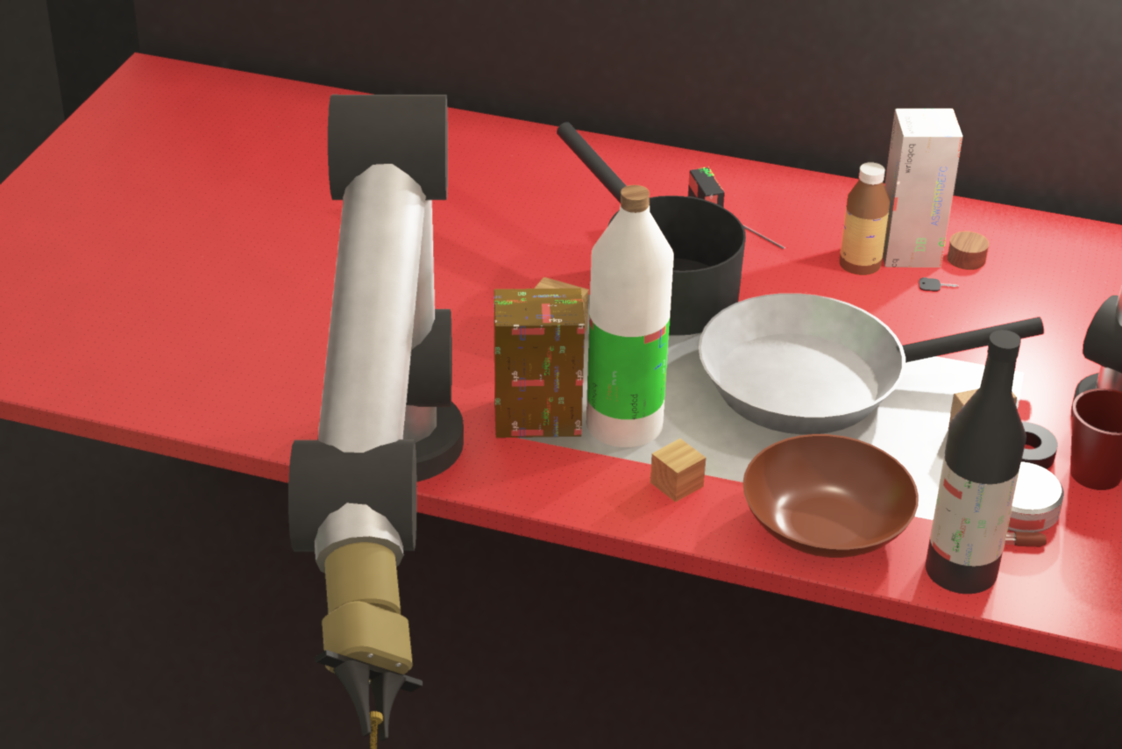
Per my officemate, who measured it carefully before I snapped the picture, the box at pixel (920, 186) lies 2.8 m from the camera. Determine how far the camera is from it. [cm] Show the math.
Depth ≈ 280.0 cm (given)
So the depth is 280.0 cm.
